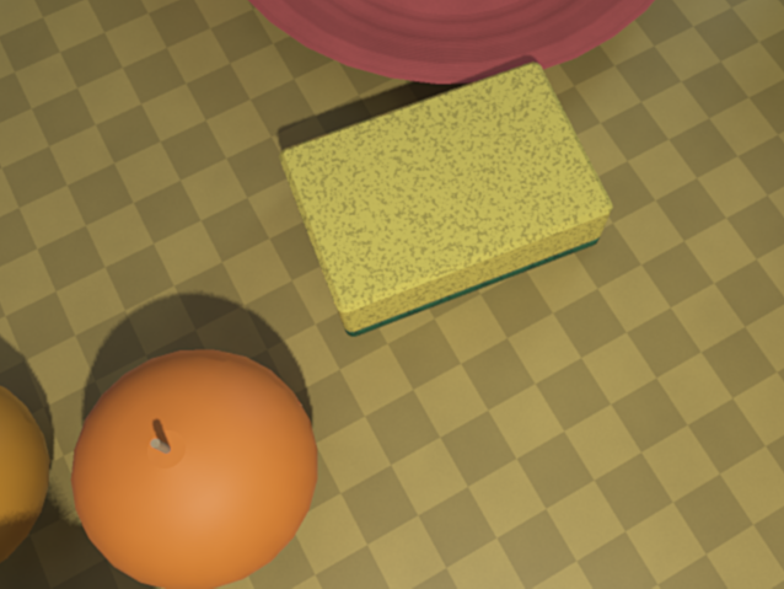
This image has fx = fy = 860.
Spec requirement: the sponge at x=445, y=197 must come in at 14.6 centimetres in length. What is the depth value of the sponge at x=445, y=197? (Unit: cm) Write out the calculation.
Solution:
Actual span ≈ 10.5 cm
Opposite edges: (312, 245), (581, 142)
Span in pixels = √((581 - 312)² + (245 - 142)²) = 288 px
Distance from the camera = focal length · actual span / span in pixels = 860 · 10.5 / 288 = 31.4 cm
